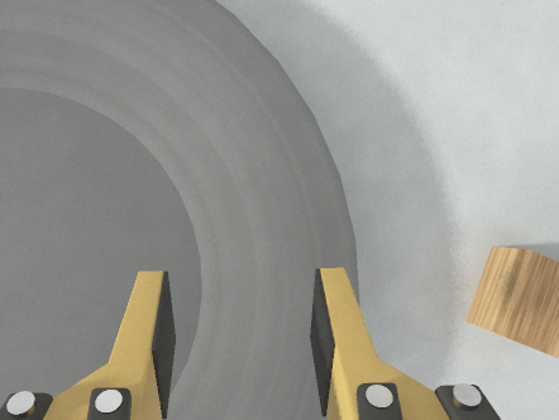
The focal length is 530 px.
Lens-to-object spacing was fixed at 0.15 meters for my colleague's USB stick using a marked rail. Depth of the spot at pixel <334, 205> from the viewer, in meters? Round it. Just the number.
0.19
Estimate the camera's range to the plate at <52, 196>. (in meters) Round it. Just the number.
0.2
